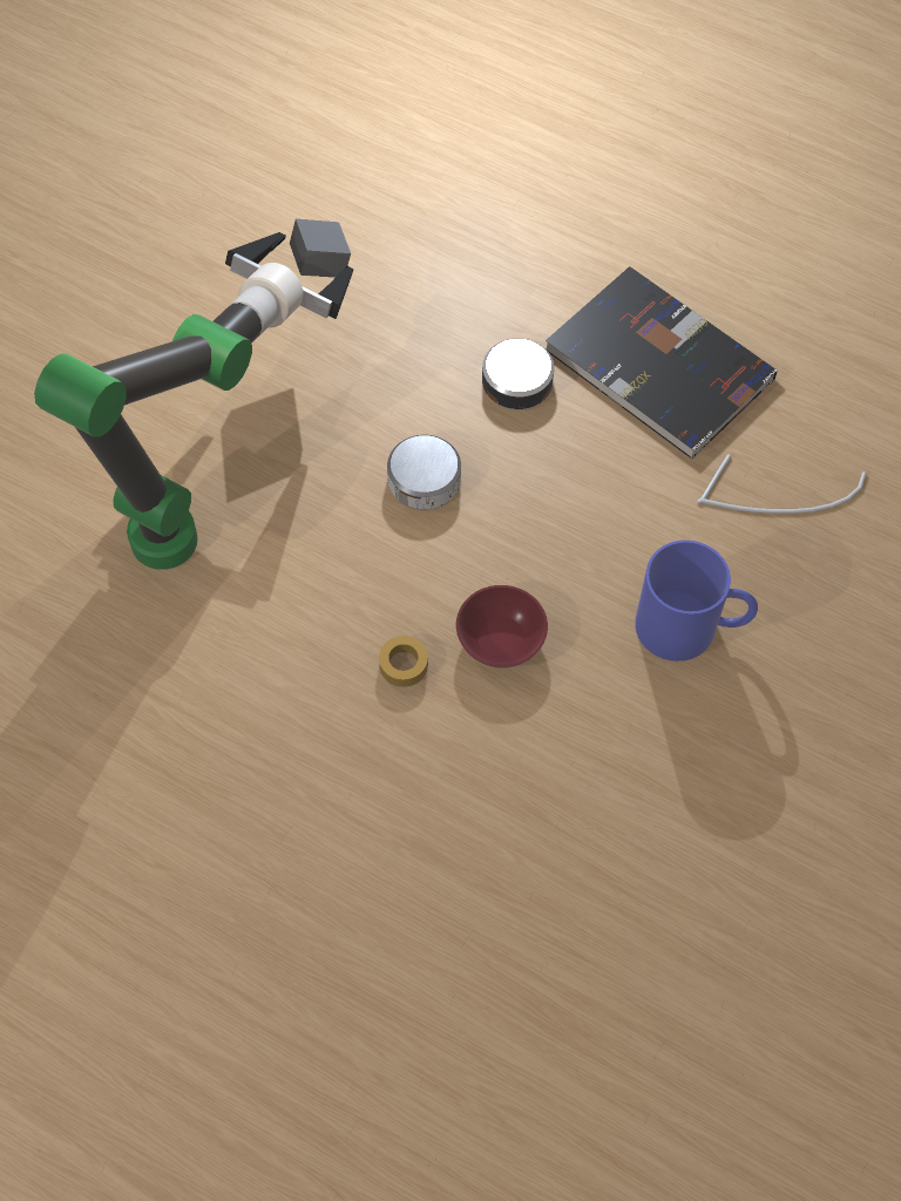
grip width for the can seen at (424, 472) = 0.08 meters
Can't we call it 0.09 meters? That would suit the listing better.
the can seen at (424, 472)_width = 0.08 meters
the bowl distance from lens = 1.81 meters
